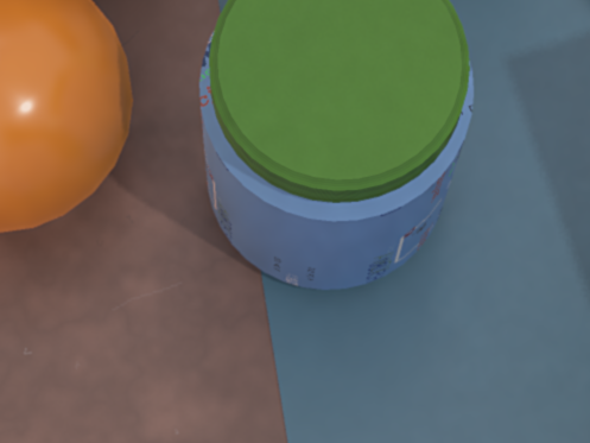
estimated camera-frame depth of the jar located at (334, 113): 0.5 metres
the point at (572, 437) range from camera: 0.59 metres
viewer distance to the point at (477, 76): 0.61 metres
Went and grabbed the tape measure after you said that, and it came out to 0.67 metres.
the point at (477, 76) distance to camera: 0.67 metres
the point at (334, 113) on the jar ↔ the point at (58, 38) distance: 0.09 metres
